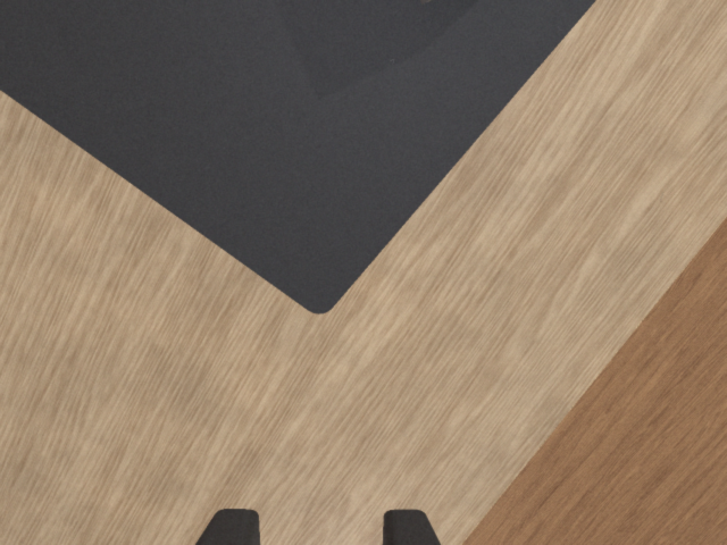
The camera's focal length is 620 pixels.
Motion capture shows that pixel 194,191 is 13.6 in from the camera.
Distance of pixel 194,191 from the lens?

13.6 in

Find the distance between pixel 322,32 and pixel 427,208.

4.3 in

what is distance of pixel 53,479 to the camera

16.4 in

